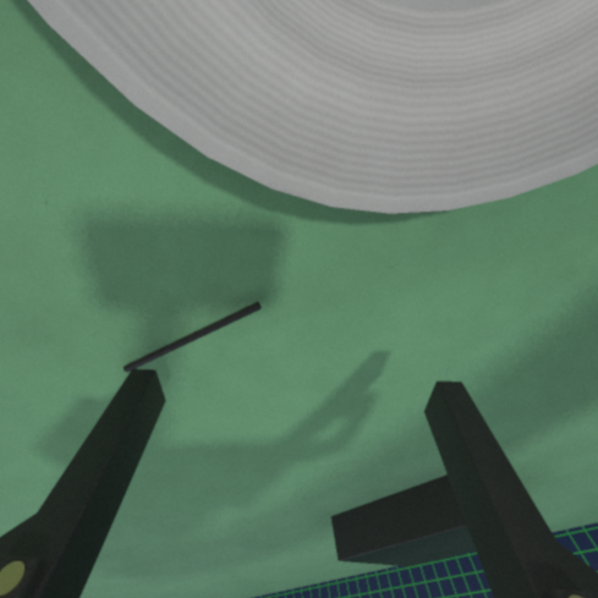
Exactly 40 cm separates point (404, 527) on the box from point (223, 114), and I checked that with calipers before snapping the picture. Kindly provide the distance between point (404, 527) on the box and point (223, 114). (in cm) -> 40 cm
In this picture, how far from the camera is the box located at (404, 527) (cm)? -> roughly 33 cm
